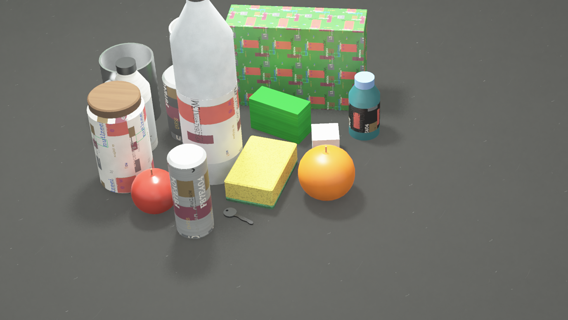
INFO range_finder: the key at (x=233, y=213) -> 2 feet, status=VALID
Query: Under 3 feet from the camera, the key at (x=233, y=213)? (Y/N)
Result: Y
